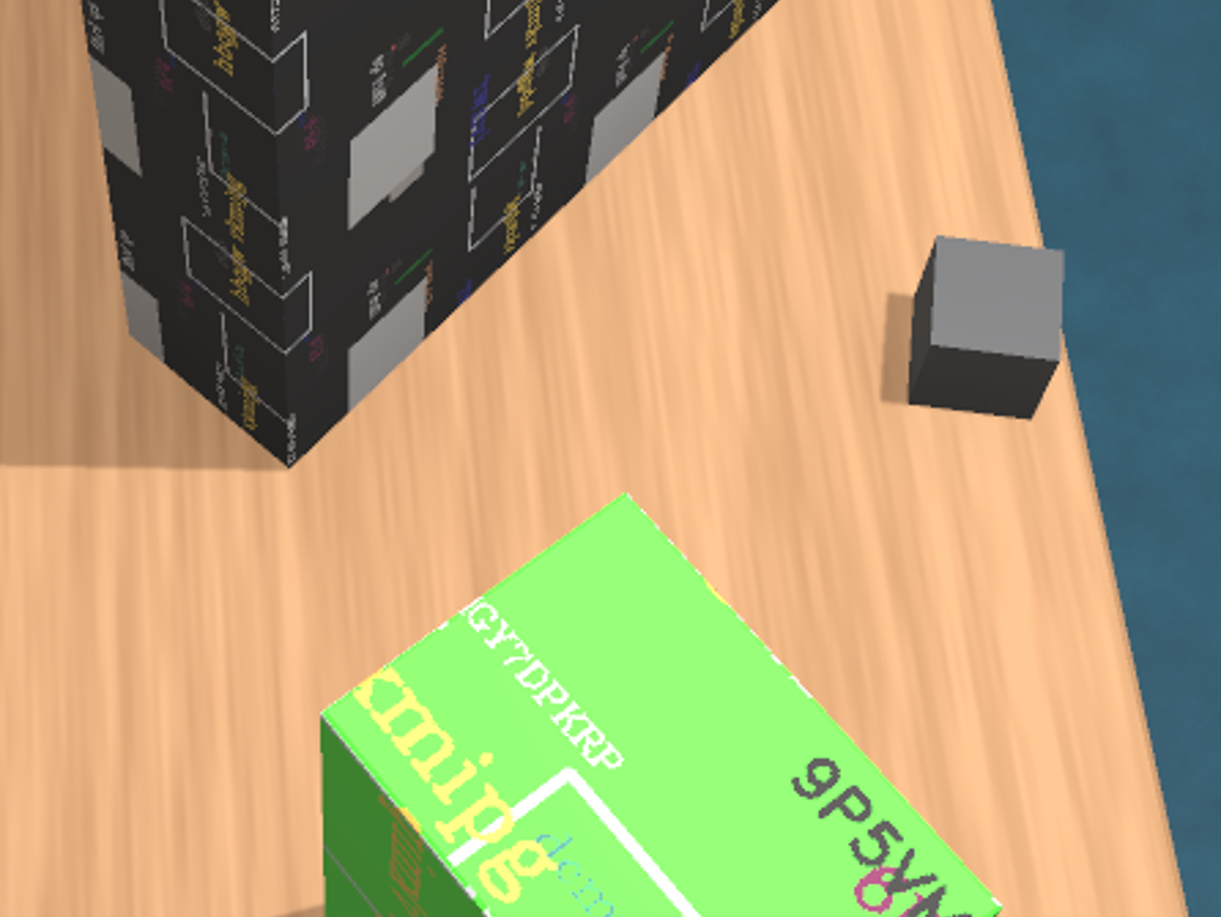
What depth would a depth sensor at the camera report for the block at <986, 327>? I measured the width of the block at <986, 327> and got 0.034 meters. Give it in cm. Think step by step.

Real size = 3.4 cm, as given
Endpoints: (914, 318), (1060, 337)
Apparent size = sqrt((1060 - 914)**2 + (337 - 318)**2) = 147 px
Focal length ~ 2720 px
Distance from the camera = focal length * real size / apparent size = 2720 * 3.4 / 147 = 62.9 cm
